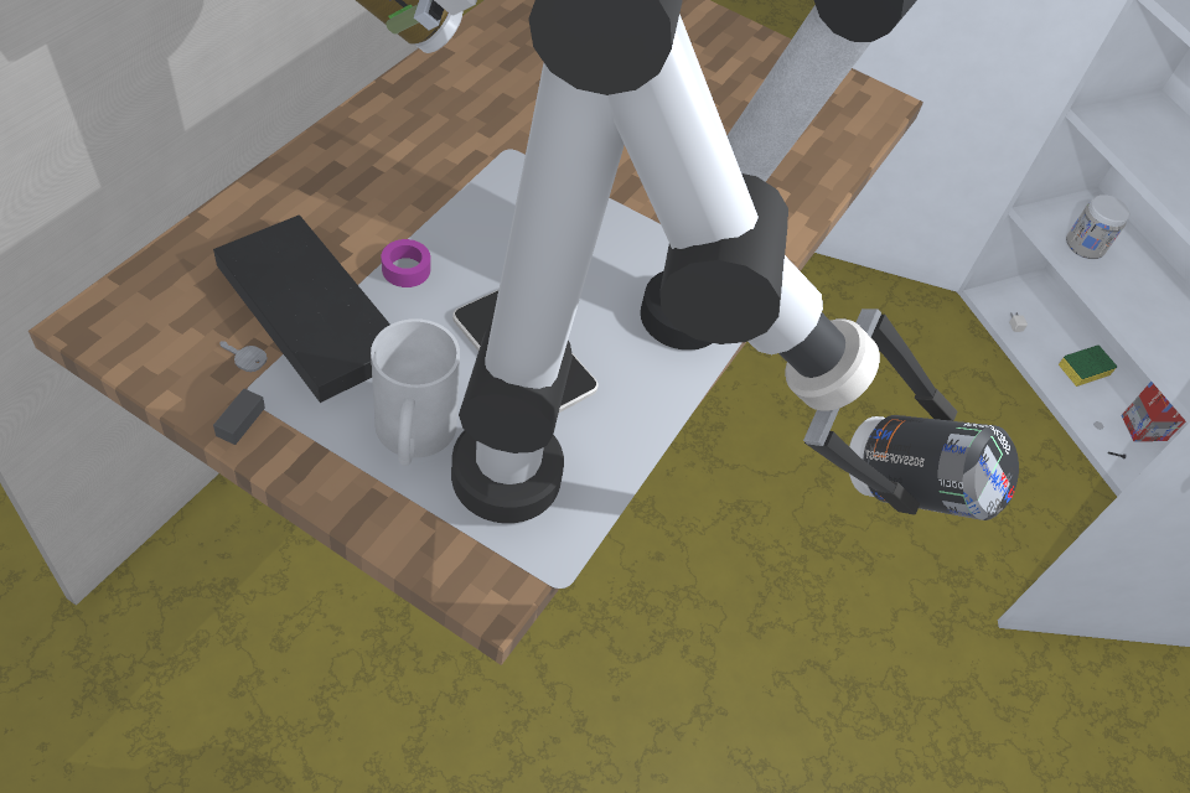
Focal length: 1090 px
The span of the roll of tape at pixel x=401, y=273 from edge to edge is 46 mm.
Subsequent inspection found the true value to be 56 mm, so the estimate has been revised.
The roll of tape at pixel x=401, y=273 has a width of 56 mm.
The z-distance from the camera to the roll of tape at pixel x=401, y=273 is 1306 mm.
